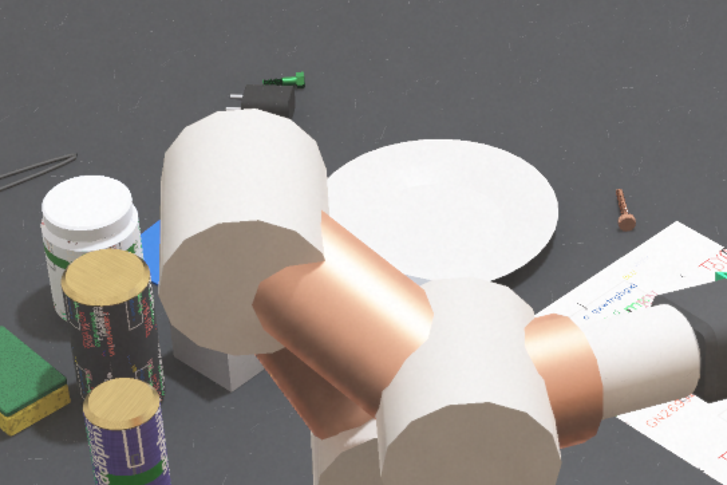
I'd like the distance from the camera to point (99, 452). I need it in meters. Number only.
1.74
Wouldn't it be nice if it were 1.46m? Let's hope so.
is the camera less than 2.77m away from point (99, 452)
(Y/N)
Y
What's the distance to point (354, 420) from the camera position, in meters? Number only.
1.54
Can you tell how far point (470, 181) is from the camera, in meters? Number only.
2.13
